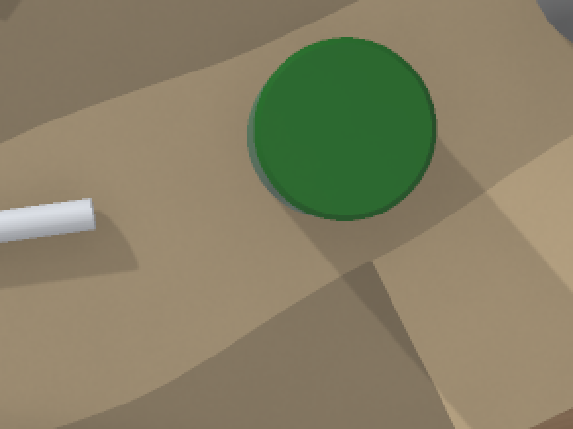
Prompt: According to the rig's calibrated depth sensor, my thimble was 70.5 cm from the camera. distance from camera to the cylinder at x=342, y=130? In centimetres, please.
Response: 15.9 cm

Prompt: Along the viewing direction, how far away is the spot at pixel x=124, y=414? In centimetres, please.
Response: 17.8 cm

